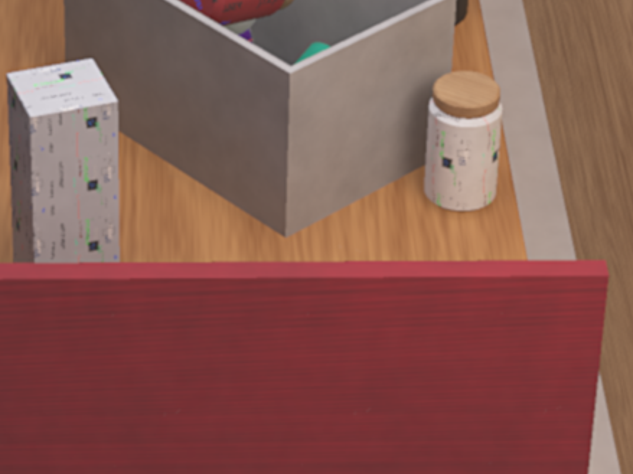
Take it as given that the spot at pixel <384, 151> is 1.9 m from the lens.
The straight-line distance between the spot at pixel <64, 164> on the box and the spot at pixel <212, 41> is 0.15 m.
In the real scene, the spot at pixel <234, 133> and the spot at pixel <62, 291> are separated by 0.32 m, point to point.
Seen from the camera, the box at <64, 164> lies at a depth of 1.74 m.
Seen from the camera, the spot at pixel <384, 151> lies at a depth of 1.9 m.
